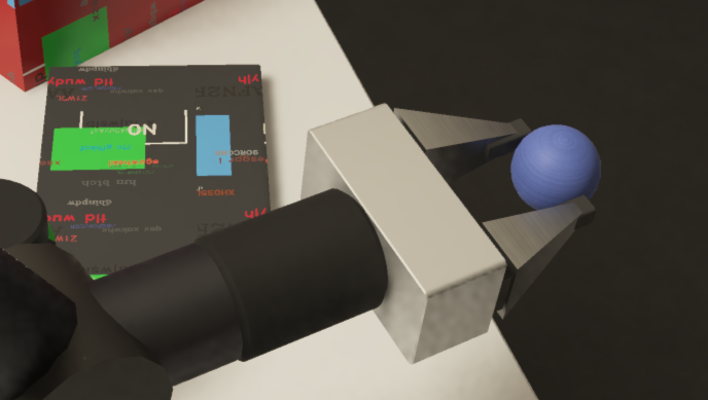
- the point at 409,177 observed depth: 0.627 m
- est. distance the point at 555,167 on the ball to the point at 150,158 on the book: 0.331 m
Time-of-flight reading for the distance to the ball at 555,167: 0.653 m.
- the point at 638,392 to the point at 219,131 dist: 1.156 m
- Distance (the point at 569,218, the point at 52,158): 0.378 m
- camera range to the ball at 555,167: 0.653 m
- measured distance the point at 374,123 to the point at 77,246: 0.268 m
